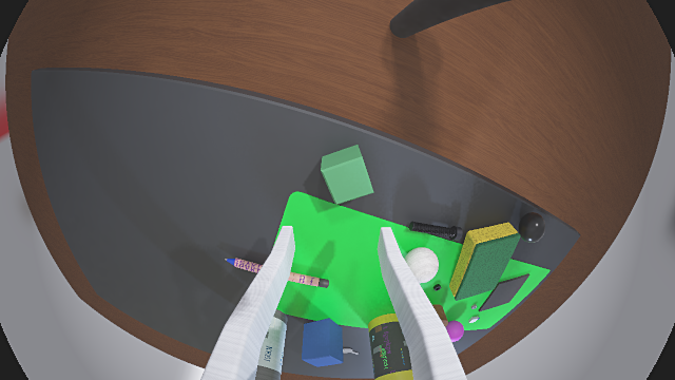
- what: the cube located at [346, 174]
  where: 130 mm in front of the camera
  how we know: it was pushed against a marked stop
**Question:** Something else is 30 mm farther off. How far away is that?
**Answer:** 160 mm

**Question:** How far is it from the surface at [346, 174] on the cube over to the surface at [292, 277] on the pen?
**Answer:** 122 mm

